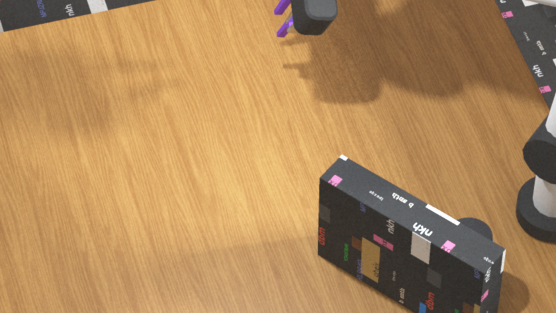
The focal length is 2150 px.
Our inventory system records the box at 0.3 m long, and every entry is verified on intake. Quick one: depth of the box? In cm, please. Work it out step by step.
Real size ≈ 30.0 cm (as stated)
Edge pixels: (319, 196), (498, 303)
Size in the image = √((498 - 319)² + (303 - 196)²) = 209 px
Distance = focal length × real size / size in the image = 2150 × 30.0 / 209 = 308.6 cm
